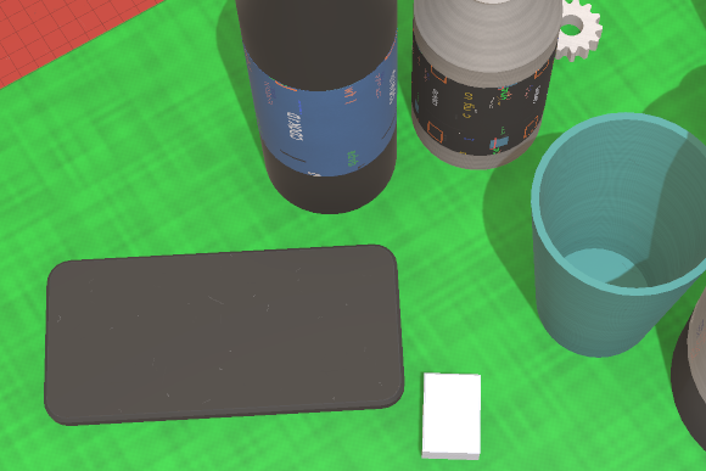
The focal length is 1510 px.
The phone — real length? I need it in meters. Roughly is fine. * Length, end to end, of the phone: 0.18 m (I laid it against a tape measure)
0.18 m.
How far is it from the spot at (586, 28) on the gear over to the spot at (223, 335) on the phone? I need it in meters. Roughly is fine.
0.26 m.
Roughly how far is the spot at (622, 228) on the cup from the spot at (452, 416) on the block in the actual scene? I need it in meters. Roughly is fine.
0.13 m.
